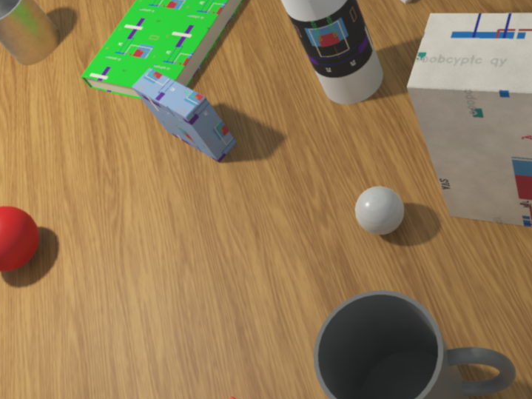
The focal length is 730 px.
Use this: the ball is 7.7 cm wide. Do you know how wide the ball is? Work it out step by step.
Actual size = 7.7 cm, as given
Answer: 7.7 cm
